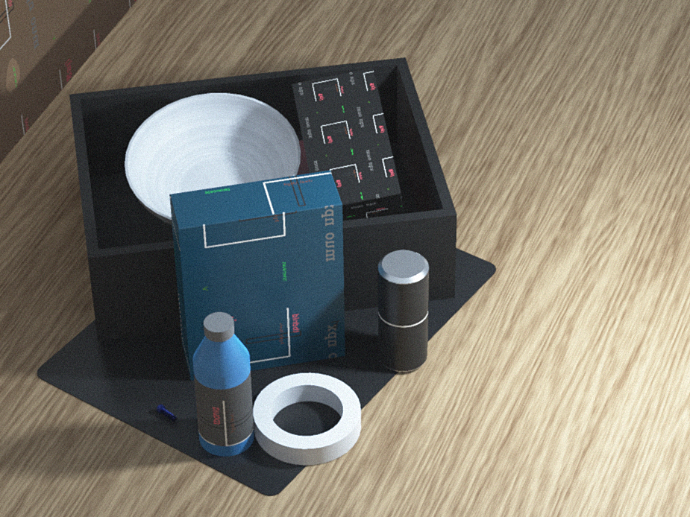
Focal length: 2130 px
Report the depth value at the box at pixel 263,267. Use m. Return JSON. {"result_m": 2.2}
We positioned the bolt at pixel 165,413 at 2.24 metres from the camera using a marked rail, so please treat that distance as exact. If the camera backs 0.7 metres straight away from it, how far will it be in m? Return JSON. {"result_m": 2.94}
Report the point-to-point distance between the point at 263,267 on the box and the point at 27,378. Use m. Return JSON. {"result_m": 0.3}
